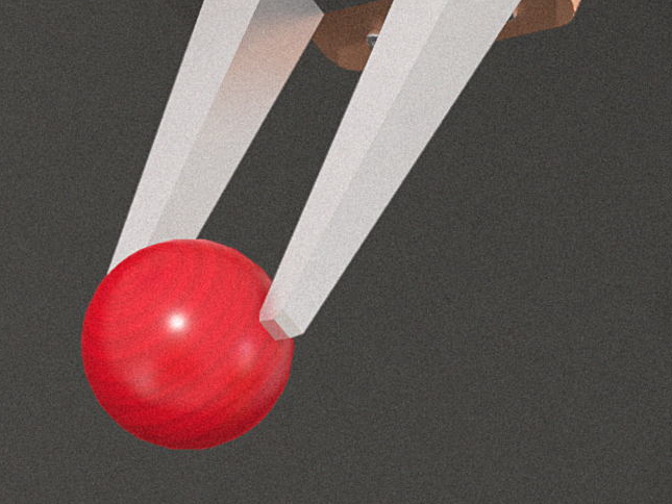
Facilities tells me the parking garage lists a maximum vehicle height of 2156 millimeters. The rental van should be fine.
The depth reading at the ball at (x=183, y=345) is 620 millimeters.
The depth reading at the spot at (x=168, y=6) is 1645 millimeters.
